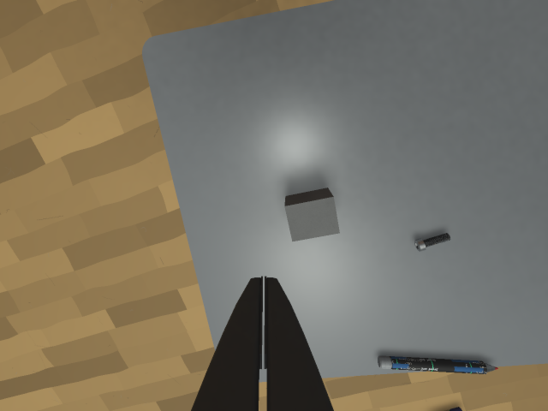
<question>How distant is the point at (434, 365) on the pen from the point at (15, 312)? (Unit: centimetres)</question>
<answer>~37.9 cm</answer>
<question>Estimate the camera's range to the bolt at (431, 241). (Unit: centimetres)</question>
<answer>~20.5 cm</answer>
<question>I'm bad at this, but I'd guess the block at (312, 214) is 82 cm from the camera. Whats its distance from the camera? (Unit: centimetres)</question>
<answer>~18.2 cm</answer>
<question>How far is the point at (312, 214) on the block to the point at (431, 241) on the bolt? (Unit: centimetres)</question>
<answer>~9.8 cm</answer>
